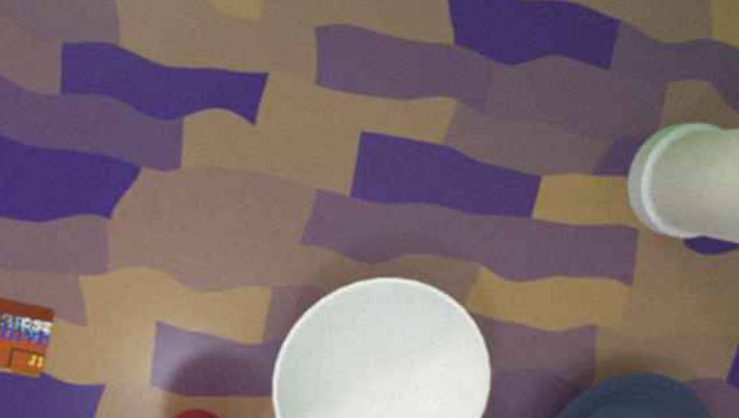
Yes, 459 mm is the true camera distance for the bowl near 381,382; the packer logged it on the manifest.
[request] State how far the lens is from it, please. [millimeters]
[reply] 459 mm.
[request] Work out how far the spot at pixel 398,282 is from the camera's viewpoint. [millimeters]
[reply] 409 mm.
